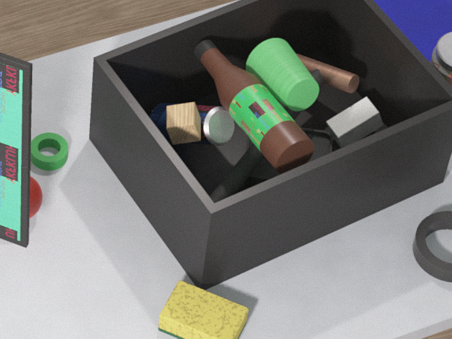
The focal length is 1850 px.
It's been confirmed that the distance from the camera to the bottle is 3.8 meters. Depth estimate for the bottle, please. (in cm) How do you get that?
Distance from the camera ≈ 380.0 cm (from the question)
There's nothing to calculate: the depth is 380.0 cm.
